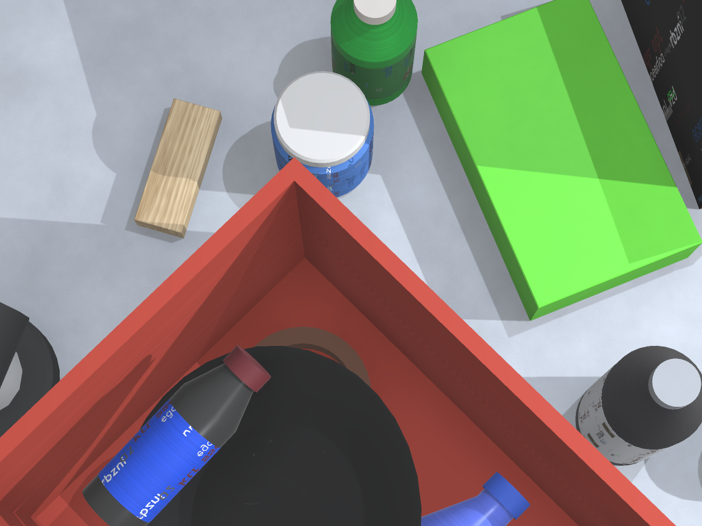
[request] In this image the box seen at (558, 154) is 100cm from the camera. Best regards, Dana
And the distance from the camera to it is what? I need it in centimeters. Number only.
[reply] 100
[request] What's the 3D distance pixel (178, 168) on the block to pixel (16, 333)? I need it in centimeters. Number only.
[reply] 18.3
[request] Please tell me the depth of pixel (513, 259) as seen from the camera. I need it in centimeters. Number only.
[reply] 99.4
